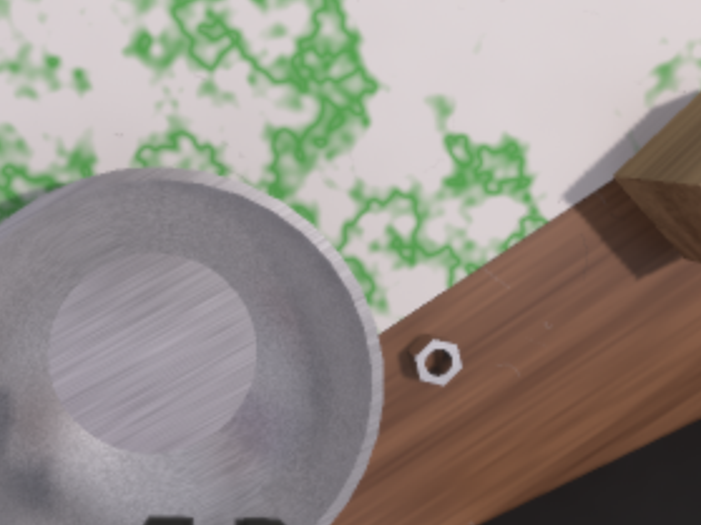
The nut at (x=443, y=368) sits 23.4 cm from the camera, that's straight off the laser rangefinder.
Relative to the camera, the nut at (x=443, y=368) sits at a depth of 23.4 cm.
